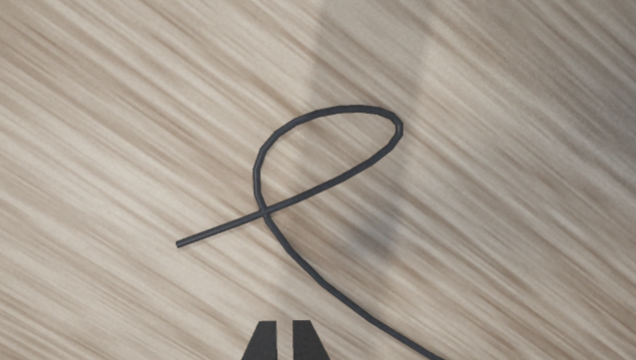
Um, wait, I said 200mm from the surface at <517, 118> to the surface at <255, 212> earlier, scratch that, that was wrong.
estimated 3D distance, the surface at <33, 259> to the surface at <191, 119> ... 119mm
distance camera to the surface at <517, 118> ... 205mm
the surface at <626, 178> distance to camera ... 219mm
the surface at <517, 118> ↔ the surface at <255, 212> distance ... 144mm
